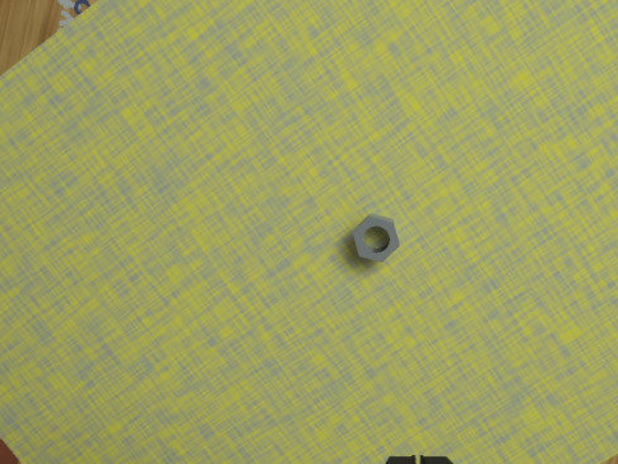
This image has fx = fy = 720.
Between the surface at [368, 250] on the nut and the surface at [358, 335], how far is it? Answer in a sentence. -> The direct distance between the surface at [368, 250] on the nut and the surface at [358, 335] works out to 4.6 cm.
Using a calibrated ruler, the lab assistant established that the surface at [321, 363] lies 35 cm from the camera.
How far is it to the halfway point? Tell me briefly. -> Going by the figure you gave, it's 17.5 cm.
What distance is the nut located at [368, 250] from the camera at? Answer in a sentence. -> The nut located at [368, 250] is at a depth of 32.7 cm.
